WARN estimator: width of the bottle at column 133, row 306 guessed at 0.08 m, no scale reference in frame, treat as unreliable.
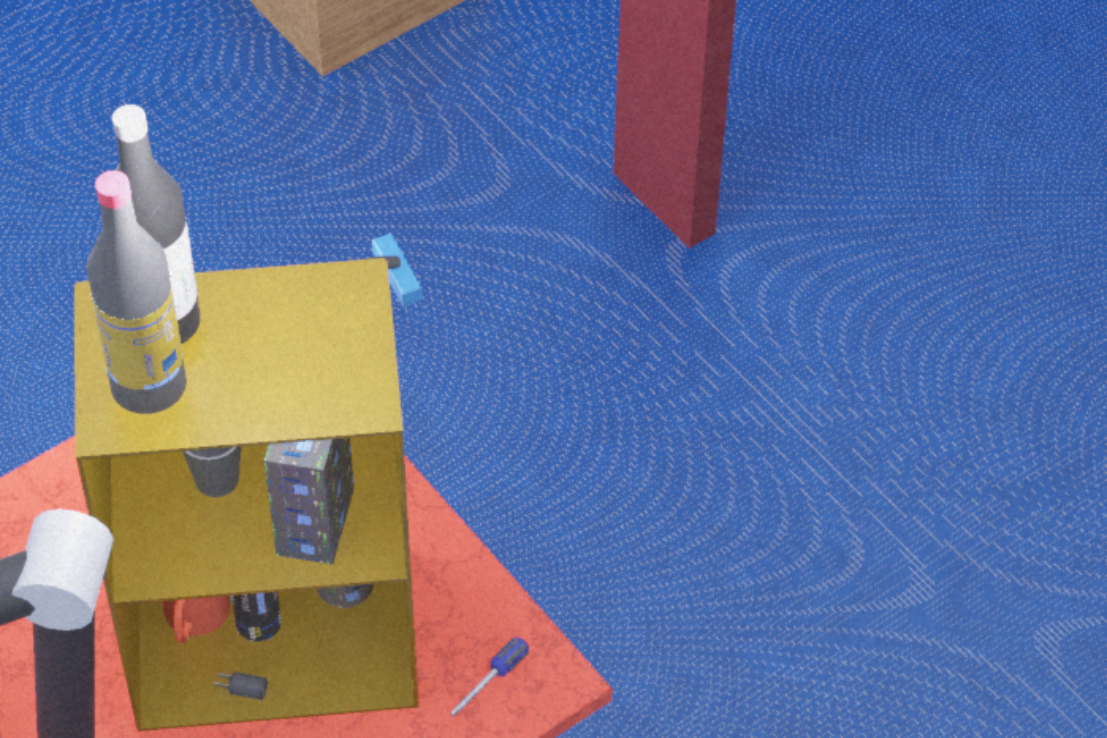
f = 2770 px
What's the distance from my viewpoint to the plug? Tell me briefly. Somewhere near 3.14 m.
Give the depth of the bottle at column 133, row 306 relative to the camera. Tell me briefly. Maybe 2.59 m.
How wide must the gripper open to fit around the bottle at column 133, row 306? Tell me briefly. Looks like 0.07 m.
